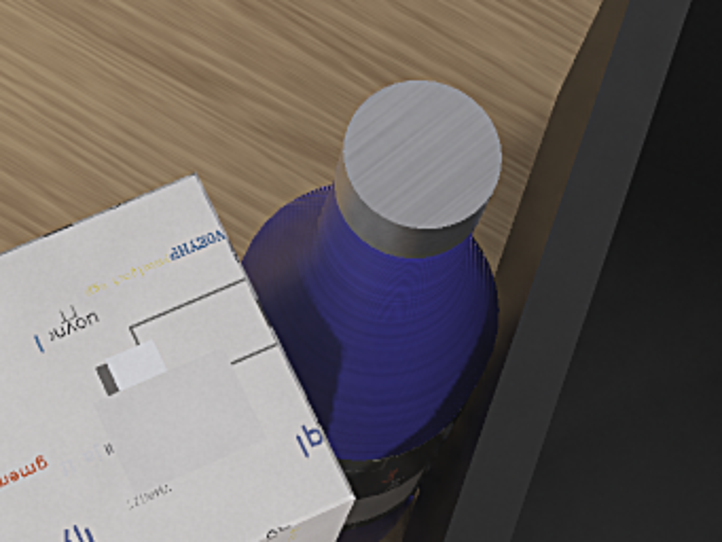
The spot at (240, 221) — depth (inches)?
27.4in.

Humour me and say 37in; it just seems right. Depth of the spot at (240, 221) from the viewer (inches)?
27.4in.

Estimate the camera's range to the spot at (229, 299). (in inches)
18.7in.

